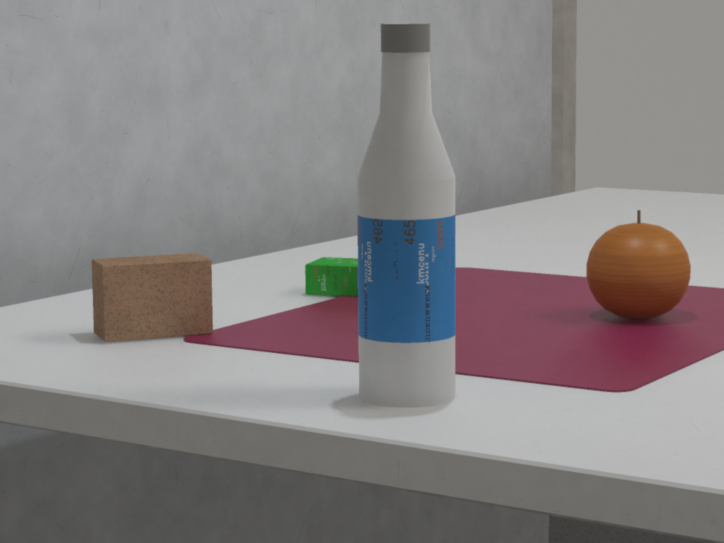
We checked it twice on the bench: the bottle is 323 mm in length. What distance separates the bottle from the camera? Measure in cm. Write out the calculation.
Real span = 32.3 cm (as stated)
Opposite edges: (406, 23), (406, 407)
Span in the image = 407 - 23 = 384 px
Focal length ≈ 1850 px
Distance from the camera = focal length · real span / span in the image = 1850 · 32.3 / 384 = 155.6 cm
